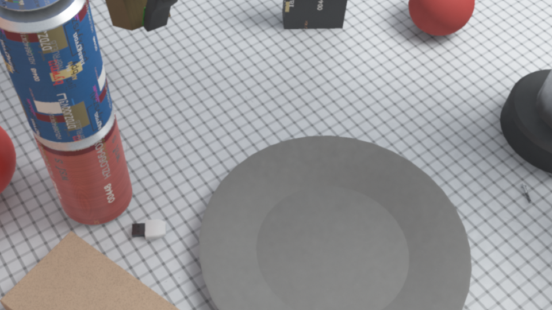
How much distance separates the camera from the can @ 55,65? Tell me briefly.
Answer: Roughly 17.2 in.
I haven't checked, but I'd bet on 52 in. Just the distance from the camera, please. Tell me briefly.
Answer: Maybe 17.2 in.
